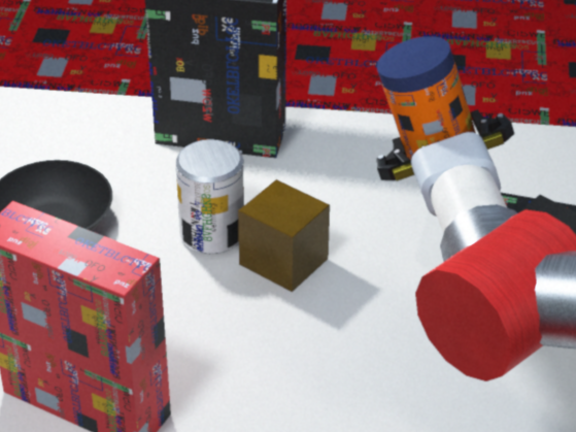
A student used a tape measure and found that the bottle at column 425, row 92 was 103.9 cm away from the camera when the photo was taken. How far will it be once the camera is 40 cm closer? 63.9 cm
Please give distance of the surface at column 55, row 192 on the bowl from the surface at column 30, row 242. 32.8 cm
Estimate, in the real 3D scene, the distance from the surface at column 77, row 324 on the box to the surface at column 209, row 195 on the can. 24.8 cm
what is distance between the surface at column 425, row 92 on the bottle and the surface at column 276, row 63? 37.2 cm
